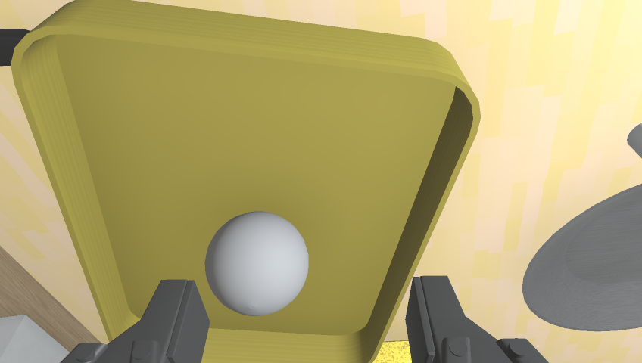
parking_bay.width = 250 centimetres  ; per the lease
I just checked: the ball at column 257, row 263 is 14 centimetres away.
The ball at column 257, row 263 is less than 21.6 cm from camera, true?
Yes.
